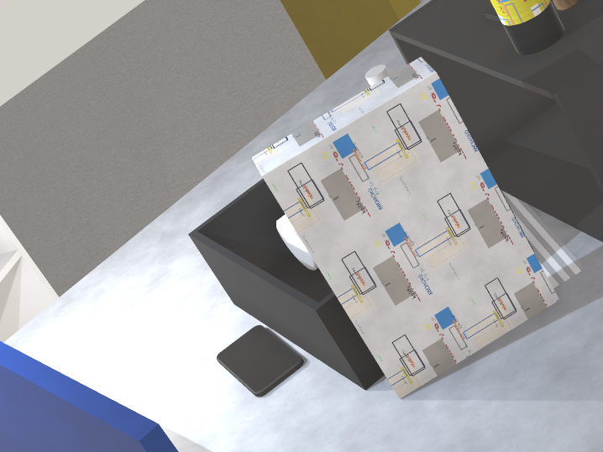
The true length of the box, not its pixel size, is 1 foot.
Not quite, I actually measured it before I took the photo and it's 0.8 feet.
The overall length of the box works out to 0.8 feet.
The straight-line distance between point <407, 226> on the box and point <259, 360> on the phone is 0.9 feet.
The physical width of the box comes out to 0.5 feet.
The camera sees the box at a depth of 4.4 feet.
